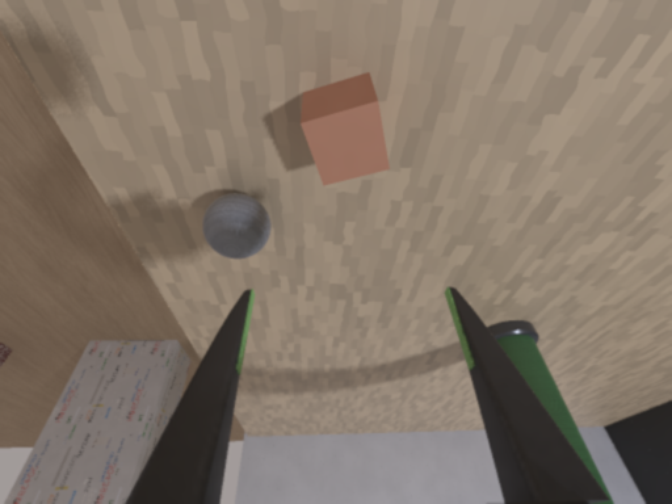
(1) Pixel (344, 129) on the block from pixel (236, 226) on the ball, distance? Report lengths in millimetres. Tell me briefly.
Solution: That's roughly 113 millimetres.
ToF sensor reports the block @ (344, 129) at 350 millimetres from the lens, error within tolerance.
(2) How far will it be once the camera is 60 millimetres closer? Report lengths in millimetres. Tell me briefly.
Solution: It works out to 290 millimetres.
